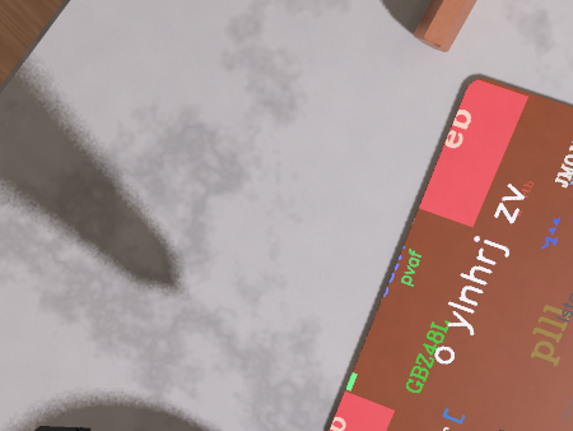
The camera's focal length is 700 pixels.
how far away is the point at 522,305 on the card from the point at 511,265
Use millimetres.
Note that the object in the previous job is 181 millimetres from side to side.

9 millimetres.

